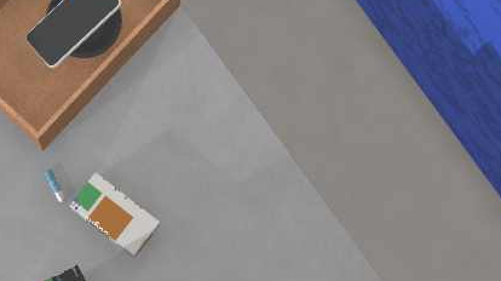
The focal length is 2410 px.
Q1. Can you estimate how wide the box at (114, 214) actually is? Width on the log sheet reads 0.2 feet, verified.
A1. 0.2 feet

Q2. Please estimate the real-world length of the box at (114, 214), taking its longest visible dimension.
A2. about 0.4 feet

